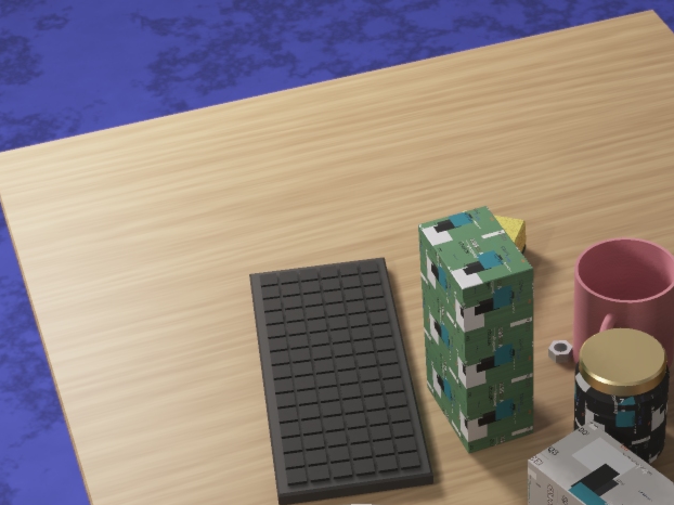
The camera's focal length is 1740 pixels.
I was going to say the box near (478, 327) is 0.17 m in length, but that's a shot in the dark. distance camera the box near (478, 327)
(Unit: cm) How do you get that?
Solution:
Real size ≈ 20.4 cm
Edges: (473, 209), (486, 447)
Apparent size = √((486 − 473)² + (447 − 209)²) = 238 px
Depth = focal length × real size / apparent size = 1740 × 20.4 / 238 = 149.1 cm
